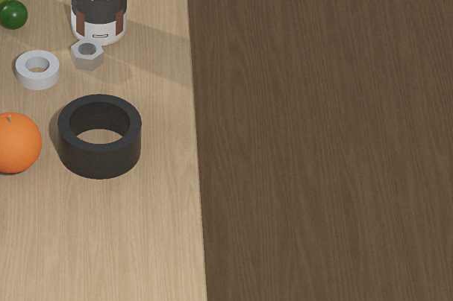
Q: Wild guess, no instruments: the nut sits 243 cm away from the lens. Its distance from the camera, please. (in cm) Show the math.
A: Actual size ≈ 4.2 cm
Edges: (71, 55), (103, 55)
Apparent size = 103 − 71 = 32 px
Focal length ≈ 1820 px
Depth = focal length × actual size ÷ apparent size = 1820 × 4.2 ÷ 32 = 238.9 cm
